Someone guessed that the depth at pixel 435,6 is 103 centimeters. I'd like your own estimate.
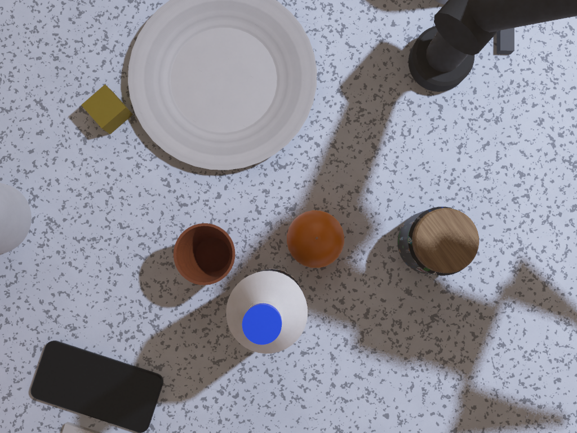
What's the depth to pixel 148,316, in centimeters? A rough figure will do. 79 centimeters
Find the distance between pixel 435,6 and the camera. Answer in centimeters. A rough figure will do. 82 centimeters
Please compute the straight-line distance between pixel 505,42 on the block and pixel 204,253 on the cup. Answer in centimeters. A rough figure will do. 45 centimeters
